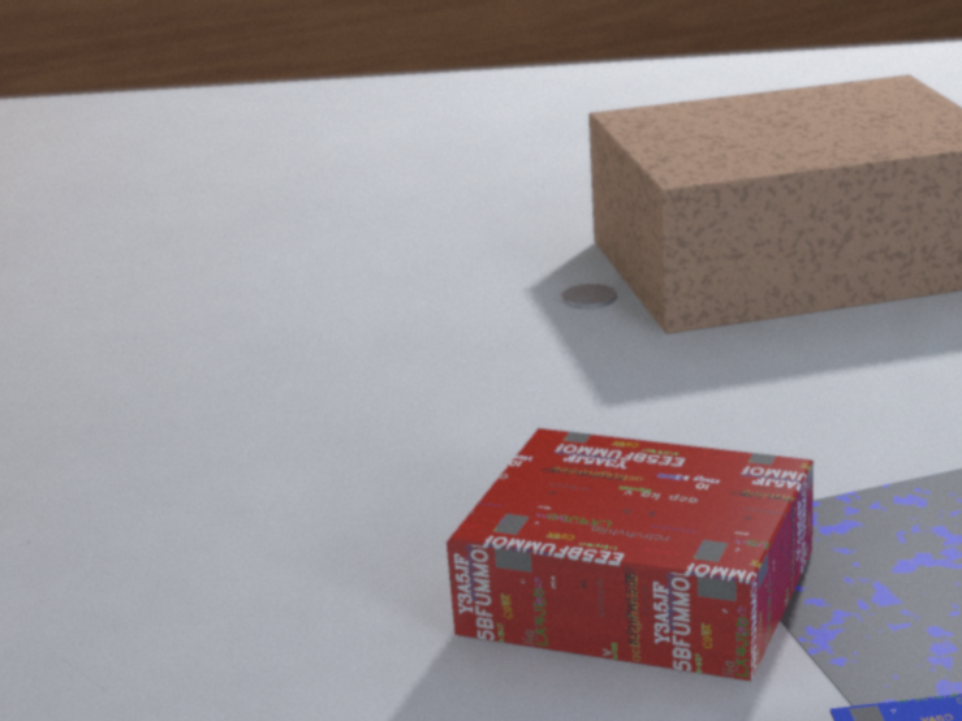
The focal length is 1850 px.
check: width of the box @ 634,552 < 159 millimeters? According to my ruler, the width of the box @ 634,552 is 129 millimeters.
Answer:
yes
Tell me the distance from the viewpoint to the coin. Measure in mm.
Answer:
The depth is 960 millimeters.
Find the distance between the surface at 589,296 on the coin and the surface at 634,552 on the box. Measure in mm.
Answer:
338 millimeters
